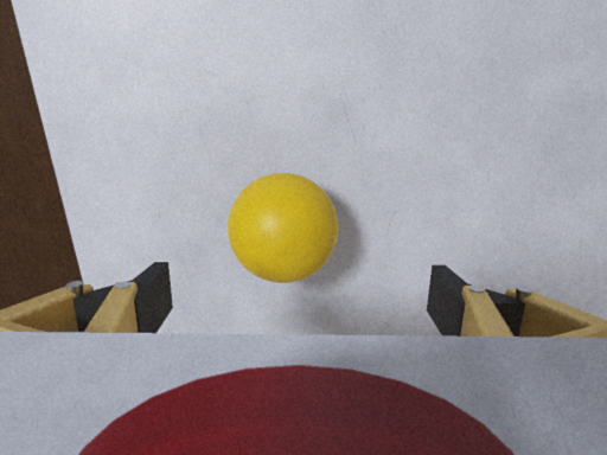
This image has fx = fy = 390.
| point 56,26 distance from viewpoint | 230 mm. |
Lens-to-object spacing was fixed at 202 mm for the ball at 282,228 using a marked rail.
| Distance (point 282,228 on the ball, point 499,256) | 171 mm. |
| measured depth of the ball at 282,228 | 202 mm. |
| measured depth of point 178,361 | 78 mm. |
